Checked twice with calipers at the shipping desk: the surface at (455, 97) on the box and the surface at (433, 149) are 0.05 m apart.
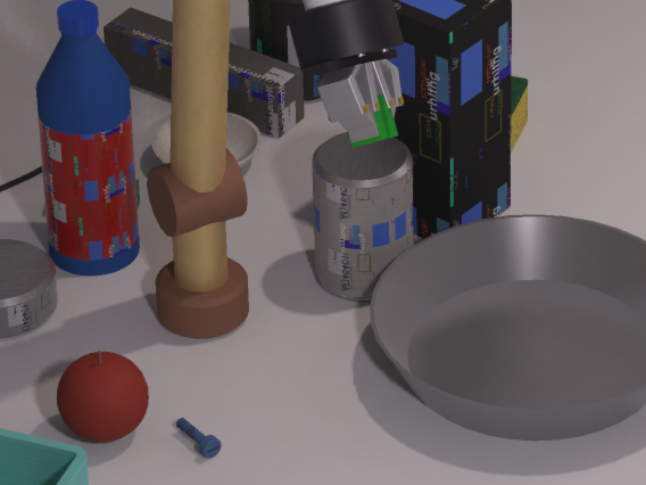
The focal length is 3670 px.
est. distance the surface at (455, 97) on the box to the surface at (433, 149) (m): 0.05
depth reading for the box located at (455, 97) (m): 2.57
